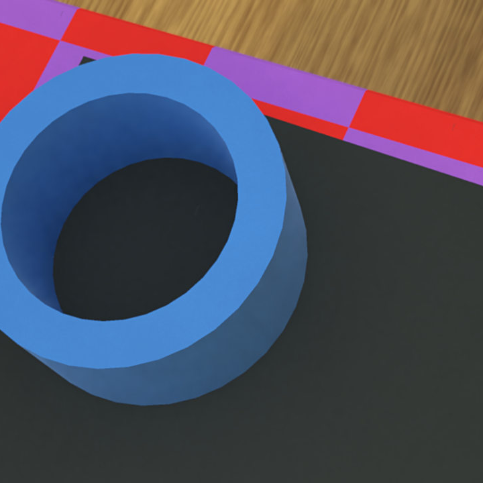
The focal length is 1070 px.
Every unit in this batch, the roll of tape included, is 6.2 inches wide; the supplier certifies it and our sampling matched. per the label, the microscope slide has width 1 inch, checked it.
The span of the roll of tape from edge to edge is 6.2 inches.
